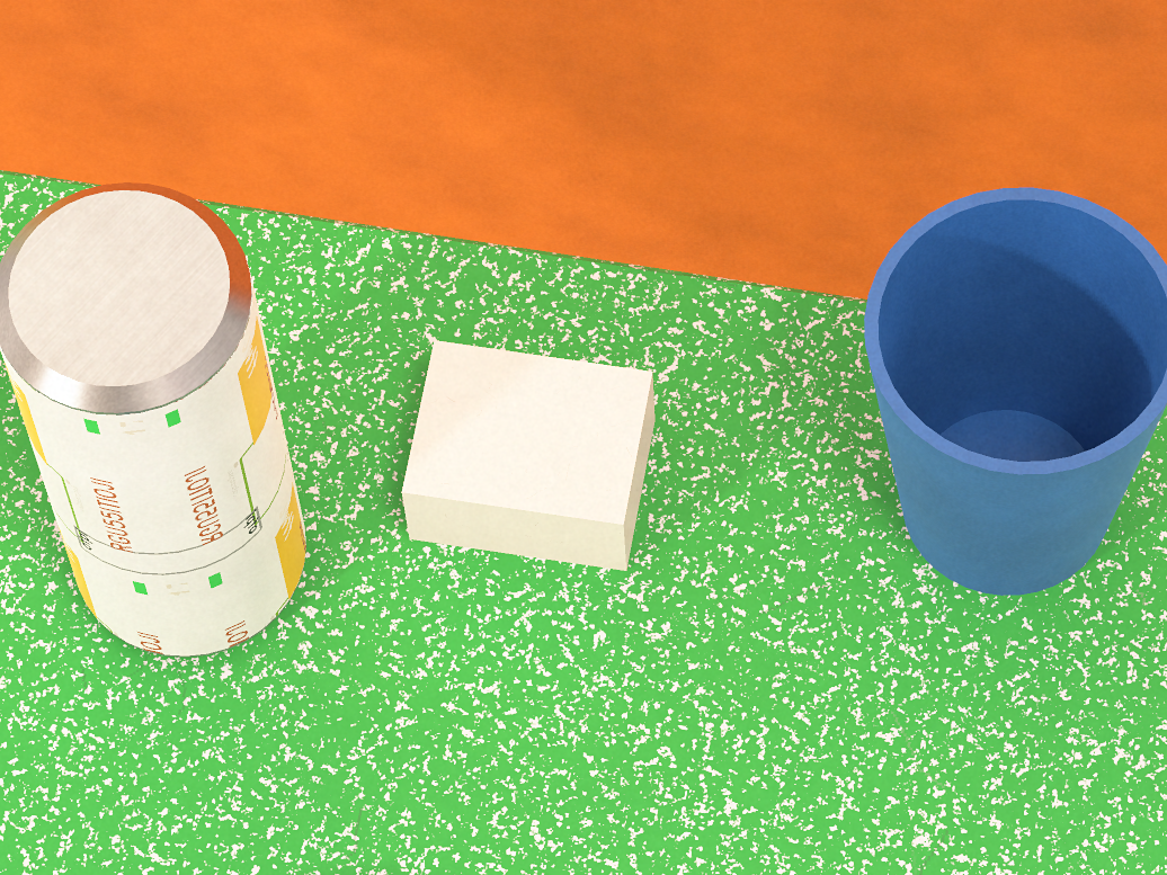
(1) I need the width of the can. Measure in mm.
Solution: About 52 millimetres
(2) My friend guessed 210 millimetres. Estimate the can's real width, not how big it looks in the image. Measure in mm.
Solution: About 52 millimetres
